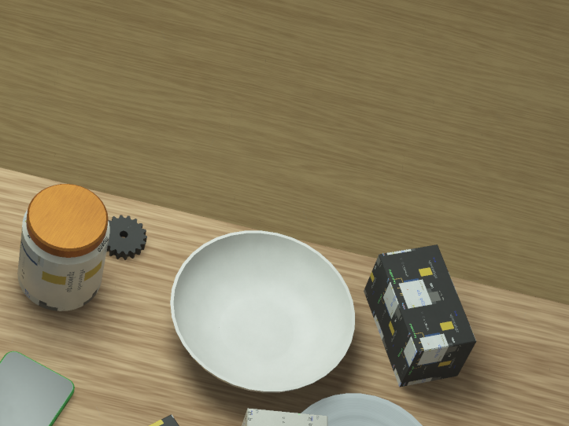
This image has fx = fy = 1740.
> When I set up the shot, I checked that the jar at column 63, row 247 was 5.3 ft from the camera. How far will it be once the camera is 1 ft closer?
4.3 ft
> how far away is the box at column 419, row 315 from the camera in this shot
5.6 ft
